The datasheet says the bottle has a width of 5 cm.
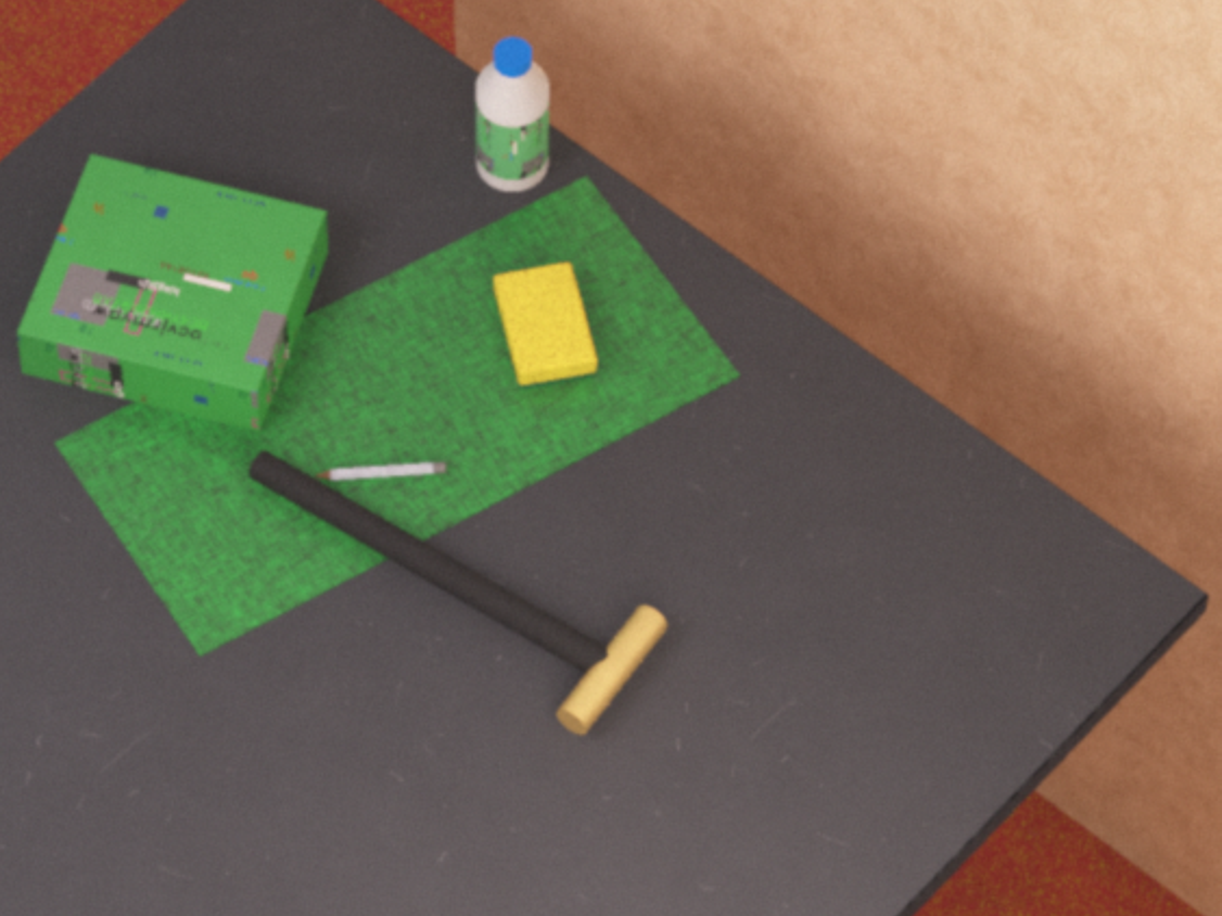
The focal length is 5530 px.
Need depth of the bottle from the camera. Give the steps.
Actual span ~ 5.0 cm (as stated)
Opposite edges: (478, 113), (548, 113)
Span in pixels = 548 - 478 = 70 px
Depth = focal length * actual span / span in pixels = 5530 * 5.0 / 70 = 395.0 cm
